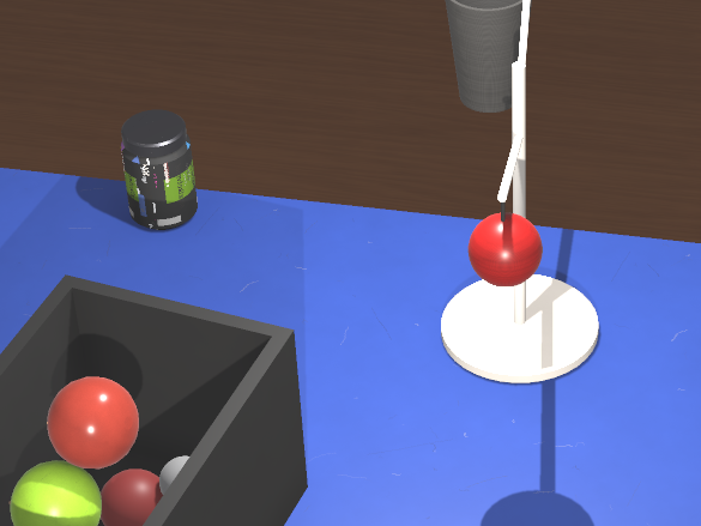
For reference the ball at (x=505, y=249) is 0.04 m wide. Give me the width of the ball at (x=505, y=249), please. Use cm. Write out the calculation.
Real span = 4.0 cm (given)
Answer: 4.0 cm
